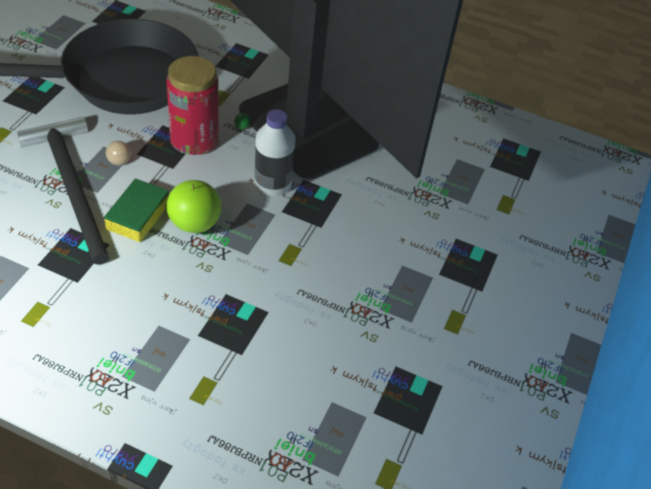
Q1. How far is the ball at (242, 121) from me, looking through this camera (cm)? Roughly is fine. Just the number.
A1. 148

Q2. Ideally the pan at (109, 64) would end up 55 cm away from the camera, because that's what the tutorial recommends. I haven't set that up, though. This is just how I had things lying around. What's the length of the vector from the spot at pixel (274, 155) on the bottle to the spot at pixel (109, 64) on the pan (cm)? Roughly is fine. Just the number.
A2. 44

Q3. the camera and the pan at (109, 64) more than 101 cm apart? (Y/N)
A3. Y

